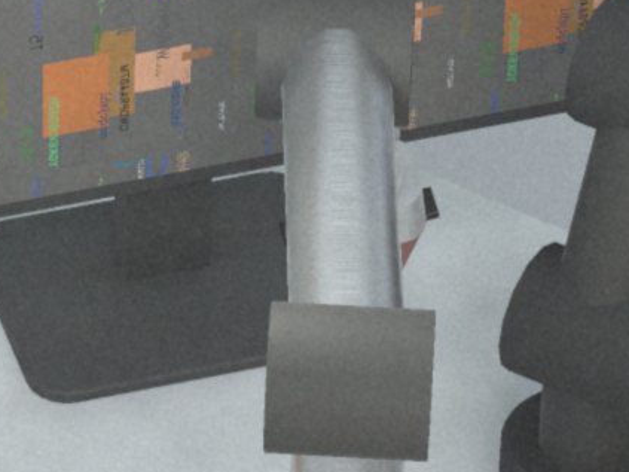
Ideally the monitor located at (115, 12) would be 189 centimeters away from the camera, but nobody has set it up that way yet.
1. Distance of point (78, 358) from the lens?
Close to 482 centimeters.
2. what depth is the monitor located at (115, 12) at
Maybe 471 centimeters.
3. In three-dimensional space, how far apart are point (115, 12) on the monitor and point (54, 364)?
About 24 centimeters apart.
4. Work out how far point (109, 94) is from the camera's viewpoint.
Looks like 476 centimeters.
